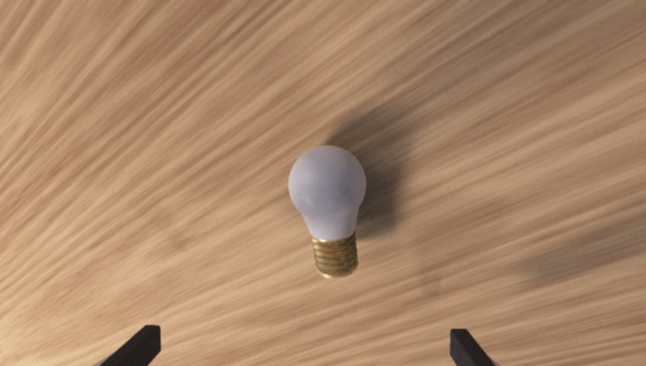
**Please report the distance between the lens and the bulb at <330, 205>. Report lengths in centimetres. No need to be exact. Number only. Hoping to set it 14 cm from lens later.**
11

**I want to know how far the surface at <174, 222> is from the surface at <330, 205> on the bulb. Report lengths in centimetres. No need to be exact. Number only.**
9

